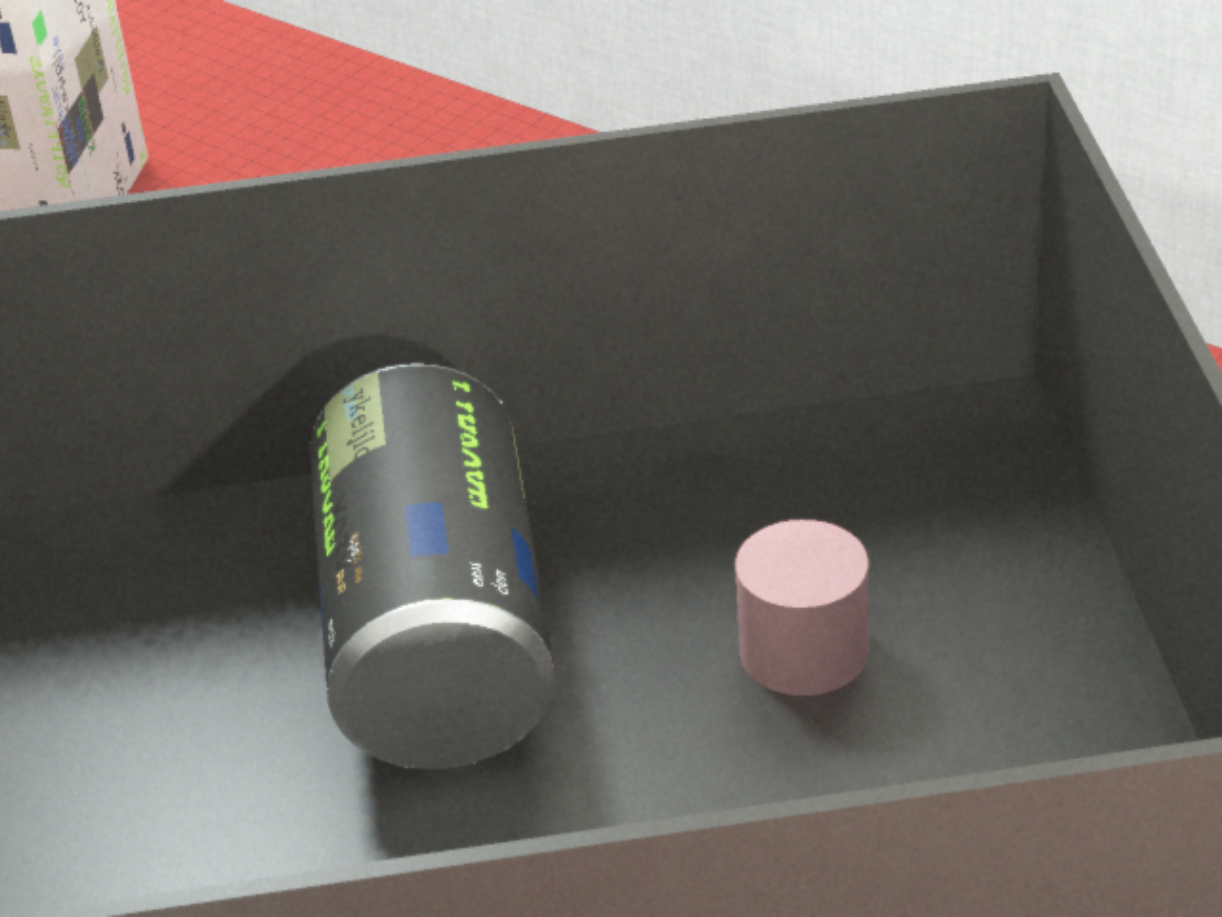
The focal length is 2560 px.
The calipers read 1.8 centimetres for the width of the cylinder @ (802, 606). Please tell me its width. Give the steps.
Physical size ≈ 1.8 cm (your figure)
There's nothing to calculate: the width is 1.8 cm.
